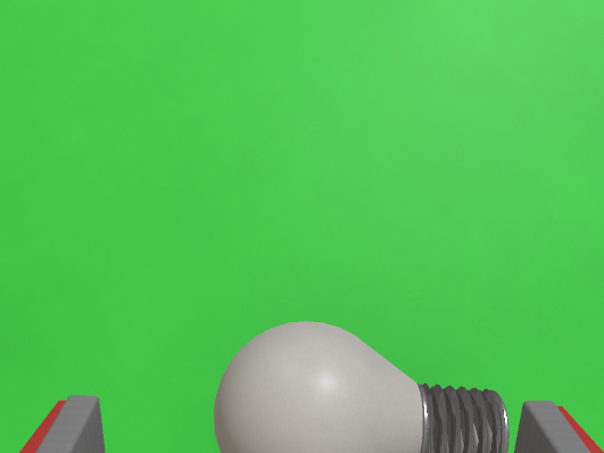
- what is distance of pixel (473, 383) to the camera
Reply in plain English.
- Relative to the camera, pixel (473, 383) sits at a depth of 215 mm.
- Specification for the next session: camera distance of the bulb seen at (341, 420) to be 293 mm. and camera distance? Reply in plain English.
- The camera is separated from the bulb seen at (341, 420) by 154 mm.
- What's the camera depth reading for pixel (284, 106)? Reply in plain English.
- The z-distance from the camera to pixel (284, 106) is 243 mm.
